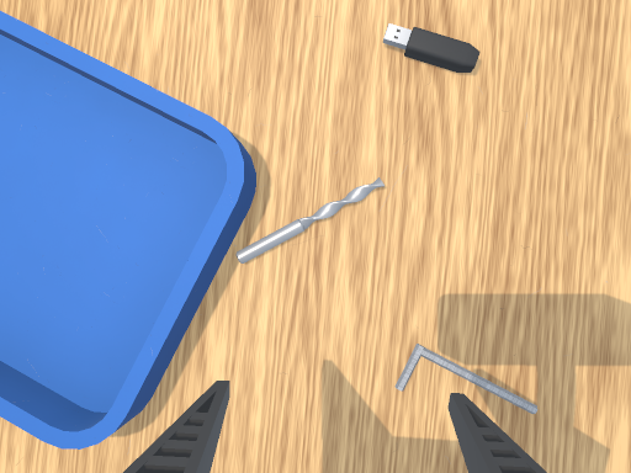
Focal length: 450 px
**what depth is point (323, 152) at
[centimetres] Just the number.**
23

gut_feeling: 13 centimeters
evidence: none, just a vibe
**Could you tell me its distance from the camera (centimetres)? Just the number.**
23

